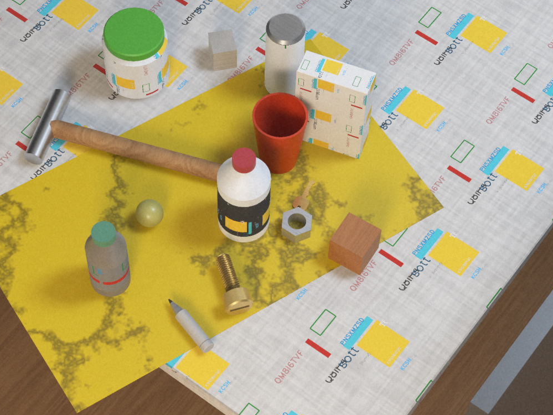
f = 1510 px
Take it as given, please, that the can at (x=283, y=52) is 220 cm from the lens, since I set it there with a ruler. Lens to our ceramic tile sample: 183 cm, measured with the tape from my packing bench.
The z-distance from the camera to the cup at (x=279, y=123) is 223 cm.
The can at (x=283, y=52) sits 220 cm from the camera.
